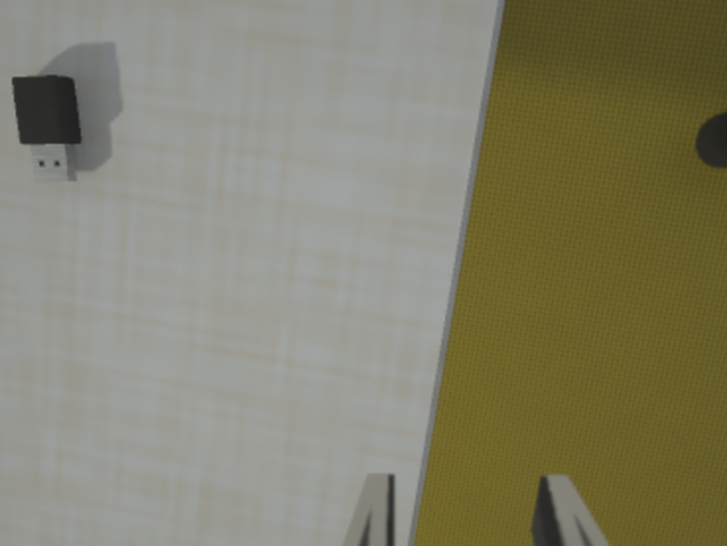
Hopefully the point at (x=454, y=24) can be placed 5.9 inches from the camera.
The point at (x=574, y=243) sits 42.5 inches from the camera.
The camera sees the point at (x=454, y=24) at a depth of 7.4 inches.
